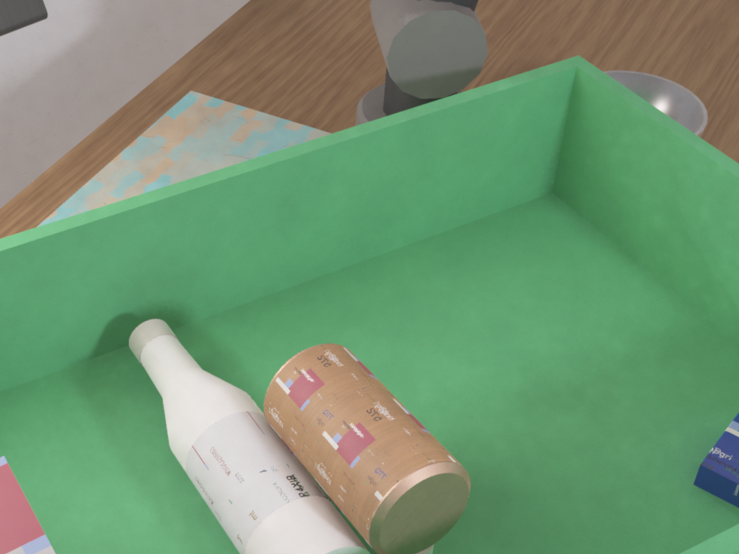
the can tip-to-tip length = 13.3 cm
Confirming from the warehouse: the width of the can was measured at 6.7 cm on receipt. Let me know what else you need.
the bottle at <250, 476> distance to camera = 75.1 cm
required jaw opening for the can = 6.7 cm
